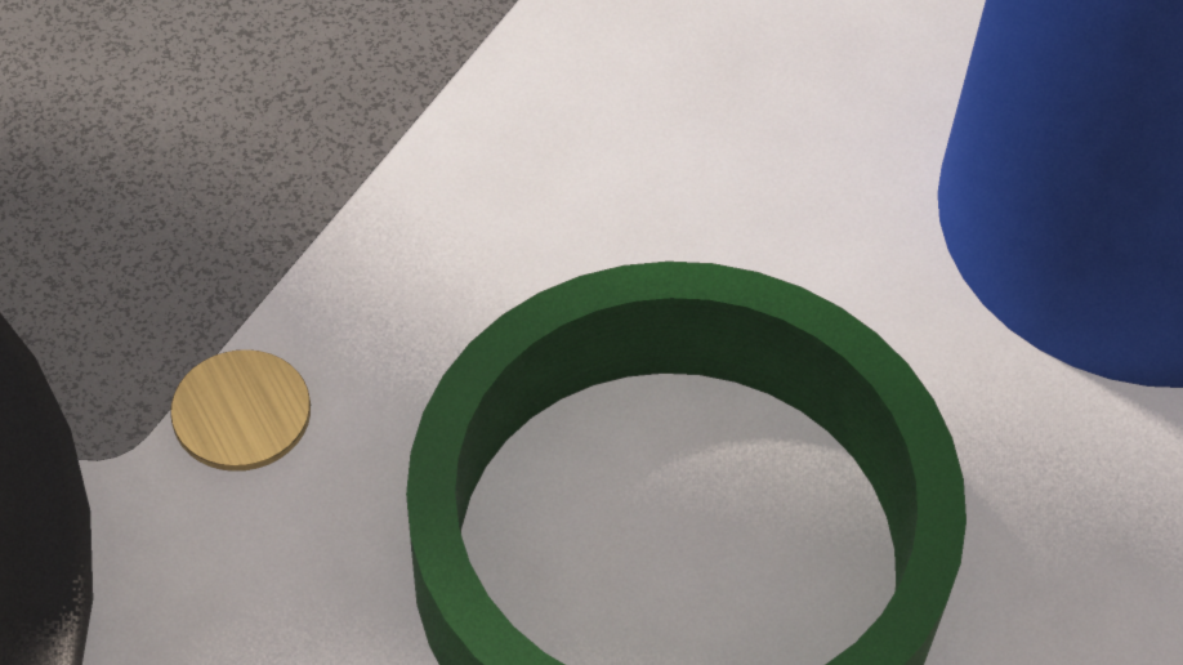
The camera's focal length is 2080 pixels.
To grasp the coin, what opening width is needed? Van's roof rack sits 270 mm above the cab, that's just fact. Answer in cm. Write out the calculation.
Distance from the camera ≈ 37.3 cm
Edge pixels: (174, 432), (307, 388)
Span in the image = √((307 - 174)² + (432 - 388)²) = 140 px
True span = distance from the camera × span in the image / focal length = 37.3 × 140 / 2080 = 2.5 cm
